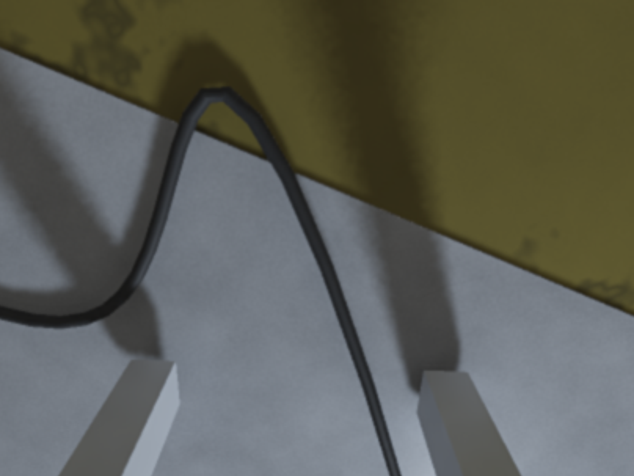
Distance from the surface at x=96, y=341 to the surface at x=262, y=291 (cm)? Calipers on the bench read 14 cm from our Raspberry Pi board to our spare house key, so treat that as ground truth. 5.9
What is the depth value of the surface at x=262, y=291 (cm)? 12.8
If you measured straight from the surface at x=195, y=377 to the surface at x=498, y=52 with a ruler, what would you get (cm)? 13.1
